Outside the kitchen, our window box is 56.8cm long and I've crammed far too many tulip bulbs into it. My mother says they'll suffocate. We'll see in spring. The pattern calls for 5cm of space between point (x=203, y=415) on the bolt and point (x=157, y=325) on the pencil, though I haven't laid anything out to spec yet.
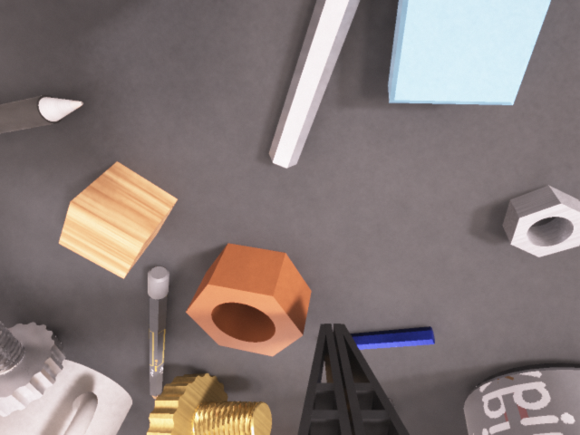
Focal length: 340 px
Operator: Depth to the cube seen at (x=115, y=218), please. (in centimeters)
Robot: 10.2
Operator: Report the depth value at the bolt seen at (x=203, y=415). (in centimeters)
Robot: 18.1
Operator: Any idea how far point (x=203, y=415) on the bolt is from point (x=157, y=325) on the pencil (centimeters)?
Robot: 5.9
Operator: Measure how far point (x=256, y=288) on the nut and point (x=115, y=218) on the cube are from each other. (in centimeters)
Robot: 4.8
